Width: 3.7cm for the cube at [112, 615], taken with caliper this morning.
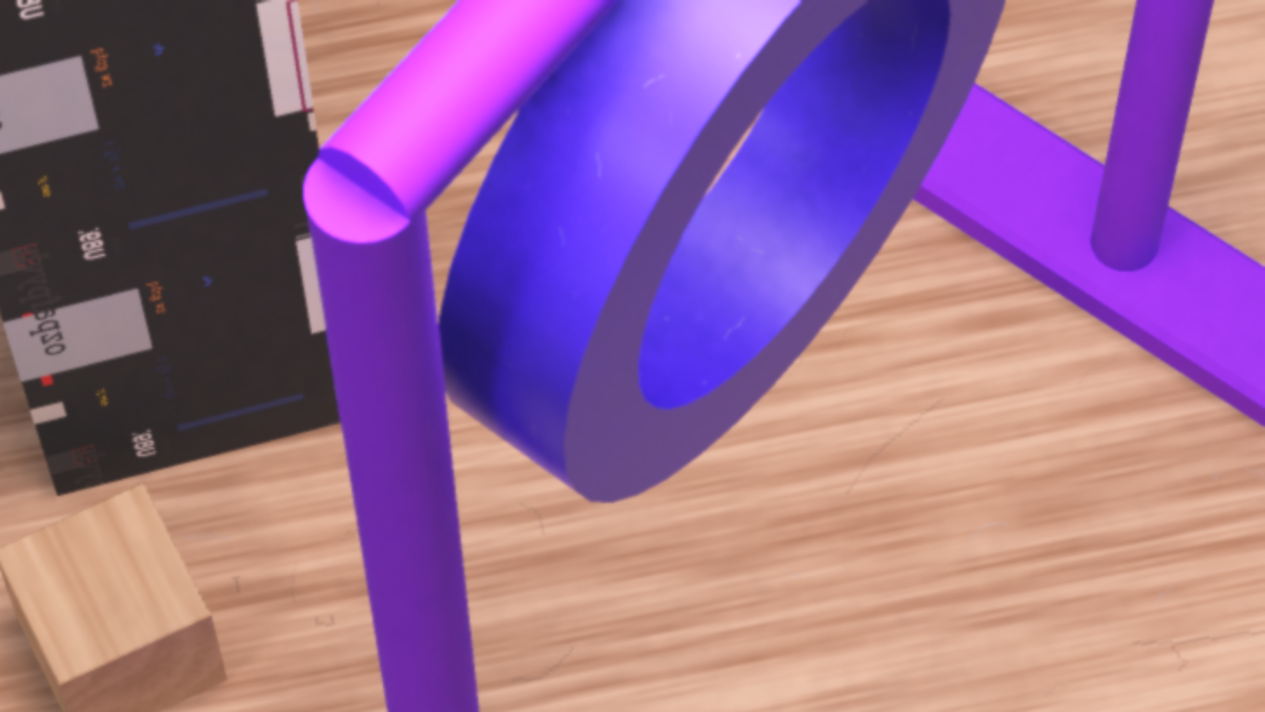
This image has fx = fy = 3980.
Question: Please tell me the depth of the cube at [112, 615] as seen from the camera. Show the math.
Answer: Real span = 3.7 cm (given)
Edges: (33, 651), (190, 578)
Span in pixels = √((190 − 33)² + (651 − 578)²) = 173 px
Distance = focal length × real span / span in pixels = 3980 × 3.7 / 173 = 85.1 cm
